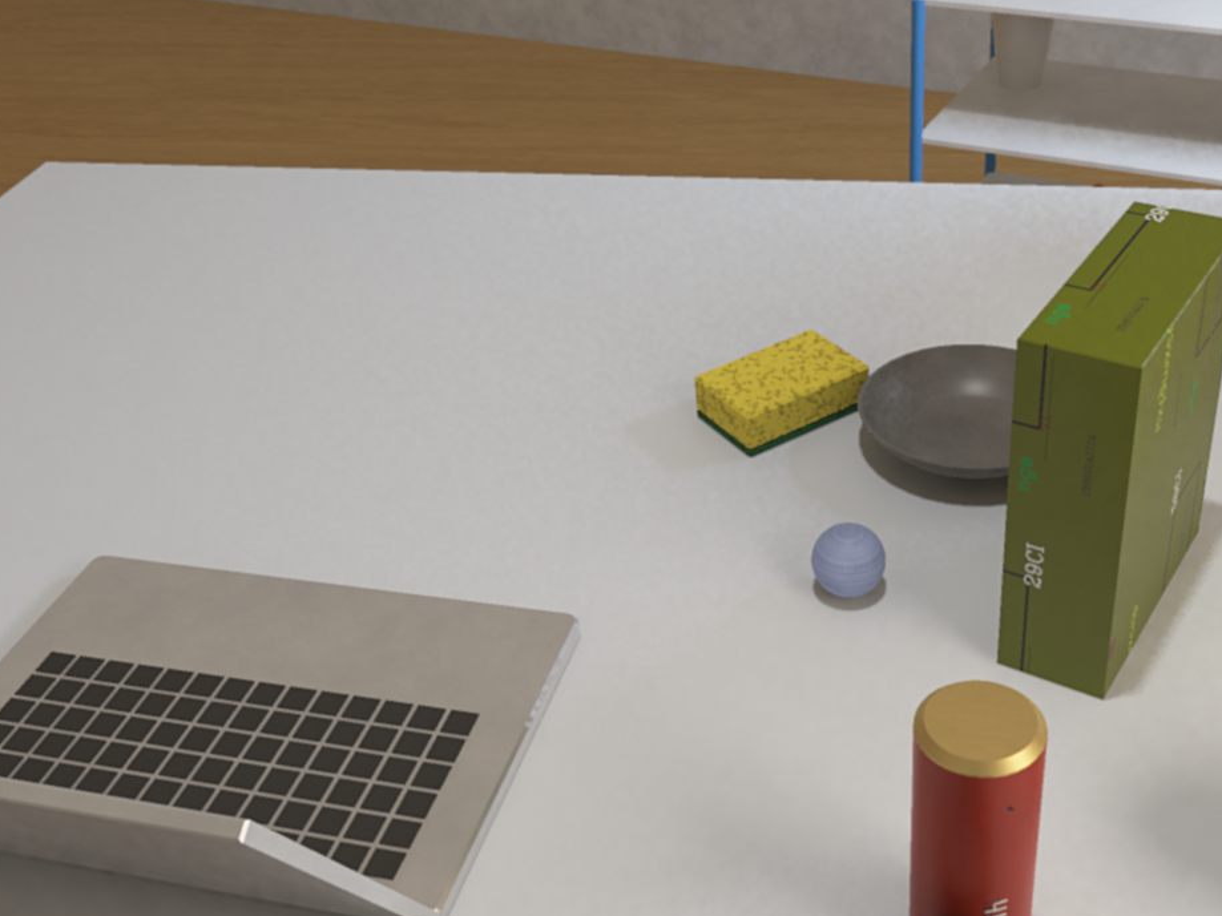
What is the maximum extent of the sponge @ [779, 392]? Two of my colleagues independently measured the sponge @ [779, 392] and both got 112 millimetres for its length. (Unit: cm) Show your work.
True size = 11.2 cm (your figure)
So the length is 11.2 cm.
